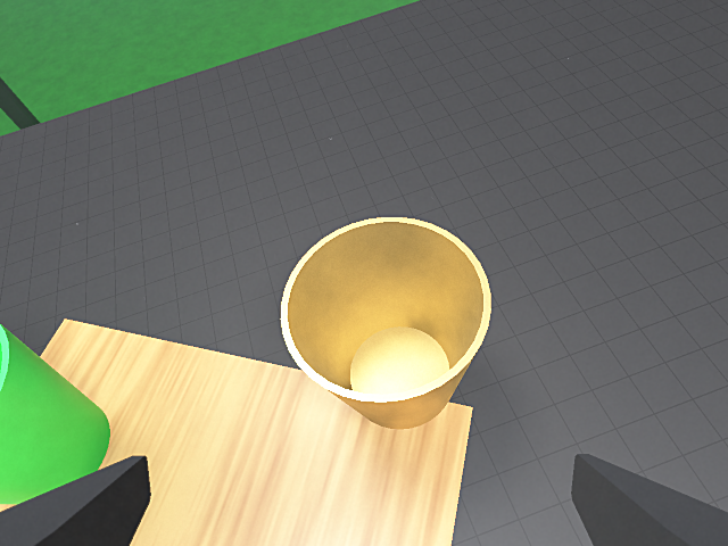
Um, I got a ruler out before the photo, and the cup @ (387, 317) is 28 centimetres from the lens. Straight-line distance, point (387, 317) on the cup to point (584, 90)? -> 25.5 centimetres.
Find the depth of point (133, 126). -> 44.2 centimetres.
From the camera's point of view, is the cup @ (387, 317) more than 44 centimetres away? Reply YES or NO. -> NO.
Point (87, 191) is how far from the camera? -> 40.2 centimetres.
